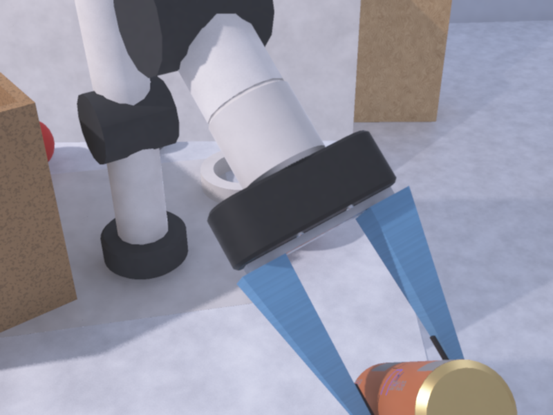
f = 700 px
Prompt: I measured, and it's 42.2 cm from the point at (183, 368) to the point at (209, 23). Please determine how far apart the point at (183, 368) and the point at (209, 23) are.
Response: 42.2 cm

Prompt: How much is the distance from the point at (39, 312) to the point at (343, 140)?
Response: 51.9 cm

